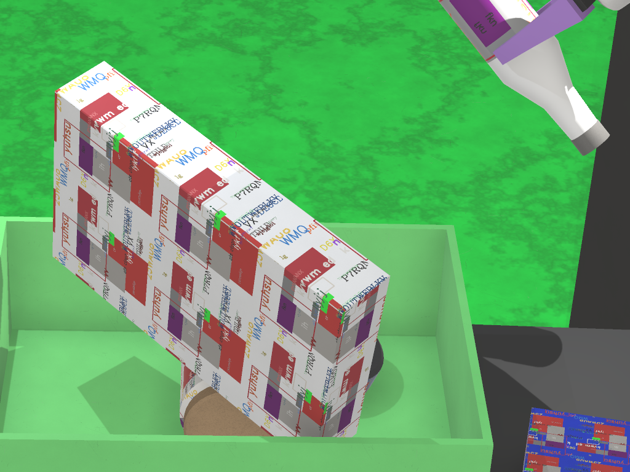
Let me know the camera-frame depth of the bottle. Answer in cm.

162 centimetres

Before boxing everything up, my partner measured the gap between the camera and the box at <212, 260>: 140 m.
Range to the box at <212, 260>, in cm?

That 140 m doesn't fit this picture. I'd estimate 142 centimetres.

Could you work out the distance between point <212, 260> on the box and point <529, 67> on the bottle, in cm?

37 centimetres

